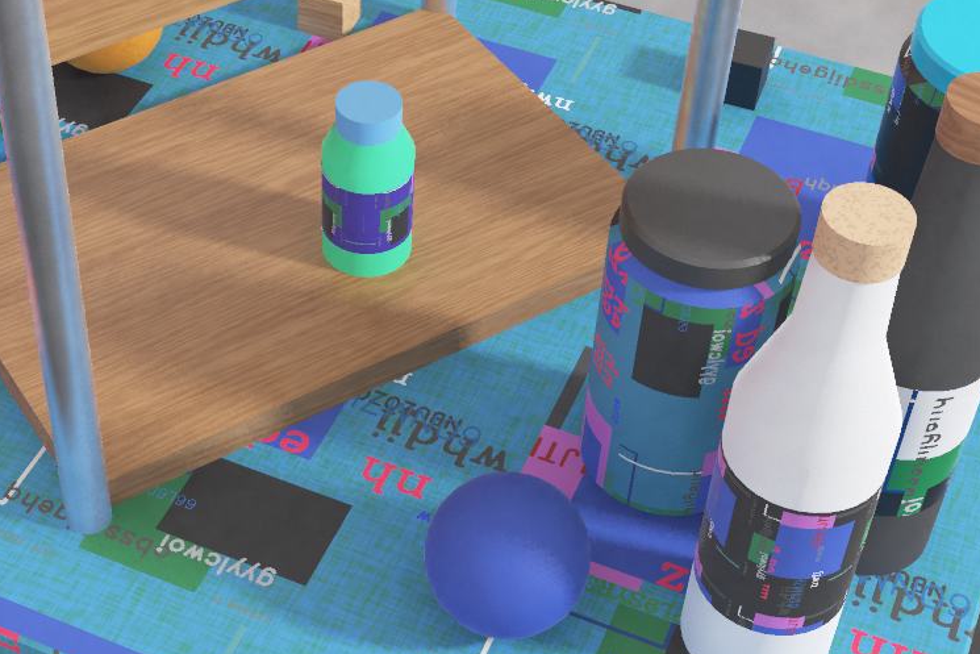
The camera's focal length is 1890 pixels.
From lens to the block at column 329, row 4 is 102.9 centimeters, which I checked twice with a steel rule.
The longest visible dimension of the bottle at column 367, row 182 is 9.4 centimeters.
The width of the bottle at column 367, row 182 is 4.2 centimeters.
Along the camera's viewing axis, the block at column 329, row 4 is 102.9 centimeters out.
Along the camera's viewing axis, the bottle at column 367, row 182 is 84.8 centimeters out.
